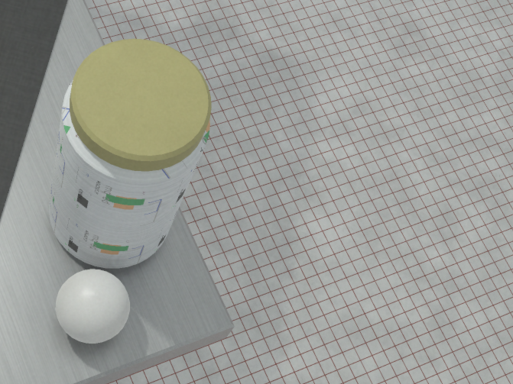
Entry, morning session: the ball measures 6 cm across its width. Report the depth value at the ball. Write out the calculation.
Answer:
Physical size = 6.0 cm, as given
Endpoints: (56, 306), (129, 306)
Apparent size = 129 - 56 = 73 px
Focal length ≈ 960 px
Distance from the camera = focal length · physical size / apparent size = 960 · 6.0 / 73 = 78.9 cm
